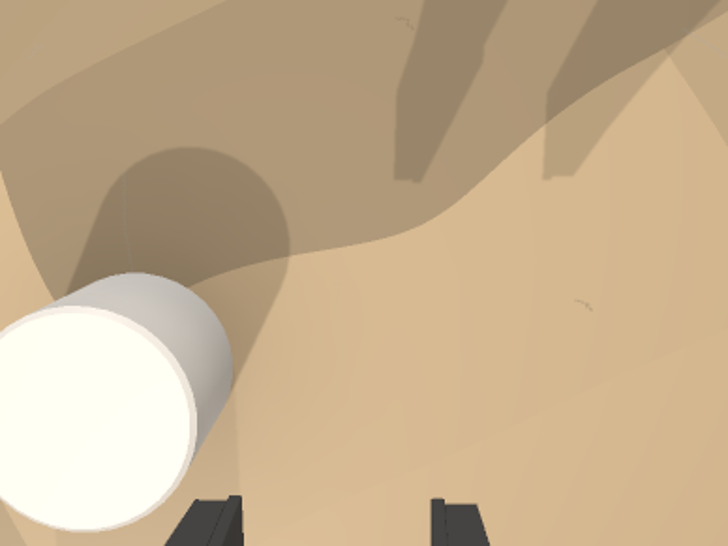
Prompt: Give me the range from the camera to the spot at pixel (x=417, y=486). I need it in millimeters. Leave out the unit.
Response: 212

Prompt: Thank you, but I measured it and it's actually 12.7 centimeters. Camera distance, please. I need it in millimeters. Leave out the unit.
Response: 127

